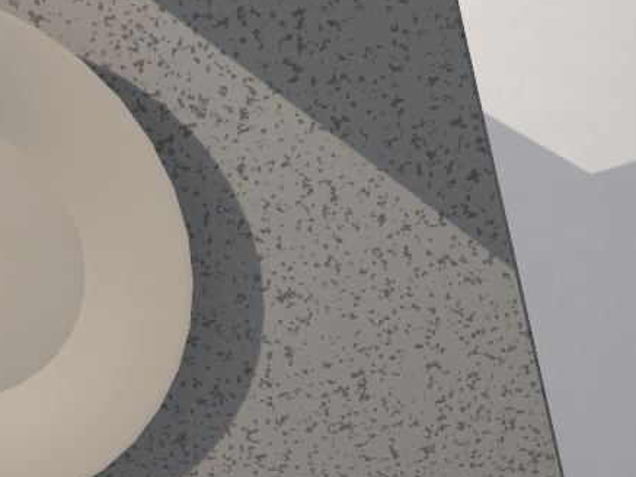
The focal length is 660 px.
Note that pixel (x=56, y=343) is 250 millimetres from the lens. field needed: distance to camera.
250 millimetres

